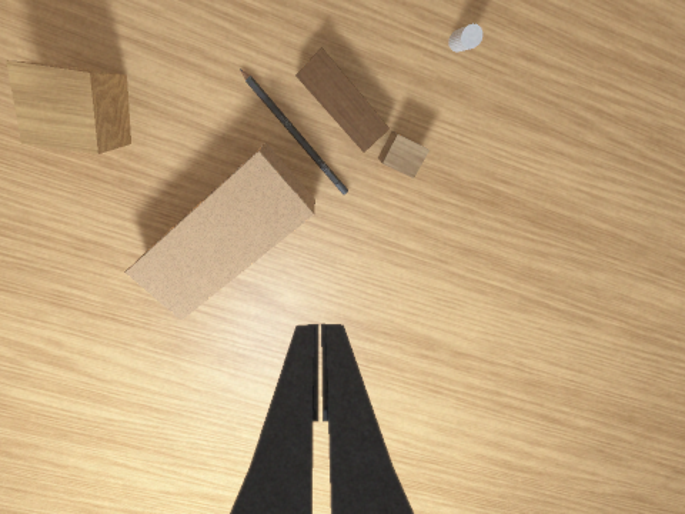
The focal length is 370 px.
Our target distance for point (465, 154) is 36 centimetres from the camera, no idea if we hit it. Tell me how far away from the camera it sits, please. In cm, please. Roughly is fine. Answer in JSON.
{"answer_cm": 38}

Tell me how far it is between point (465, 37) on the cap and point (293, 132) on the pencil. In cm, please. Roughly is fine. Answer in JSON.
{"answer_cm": 16}

